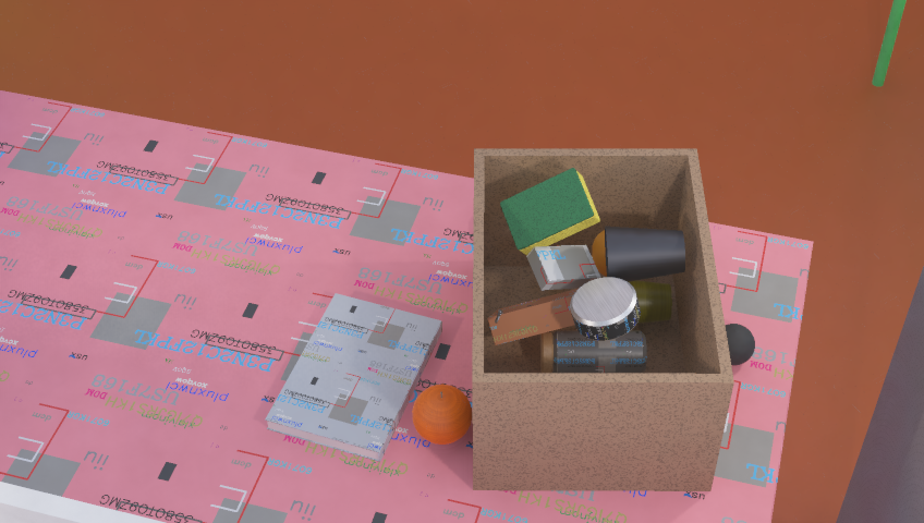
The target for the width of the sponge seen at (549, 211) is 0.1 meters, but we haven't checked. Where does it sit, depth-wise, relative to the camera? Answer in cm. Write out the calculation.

Real size: about 7.7 cm
Edge pixels: (537, 185), (561, 238)
Size in the image = sqrt((561 - 537)^2 + (238 - 185)^2) = 58 px
Focal length: about 1370 px
Distance from the camera = focal length * real size / size in the image = 1370 * 7.7 / 58 = 181.9 cm
